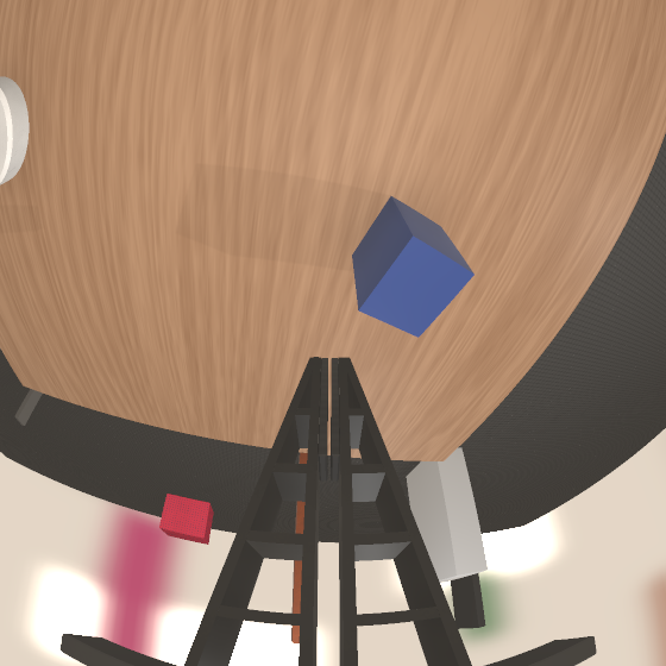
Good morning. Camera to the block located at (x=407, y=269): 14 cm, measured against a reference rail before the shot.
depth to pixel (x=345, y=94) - 13.4 cm
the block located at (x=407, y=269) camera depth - 14 cm
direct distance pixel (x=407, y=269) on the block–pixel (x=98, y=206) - 20.3 cm
